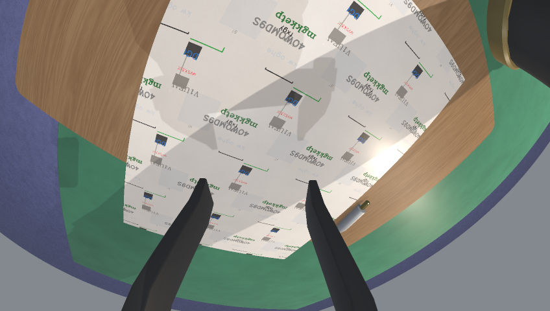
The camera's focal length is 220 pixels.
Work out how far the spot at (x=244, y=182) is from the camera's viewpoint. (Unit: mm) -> Around 173mm
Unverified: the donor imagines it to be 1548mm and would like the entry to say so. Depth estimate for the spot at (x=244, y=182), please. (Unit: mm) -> Around 173mm
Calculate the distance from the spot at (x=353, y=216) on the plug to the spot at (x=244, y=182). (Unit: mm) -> Around 121mm
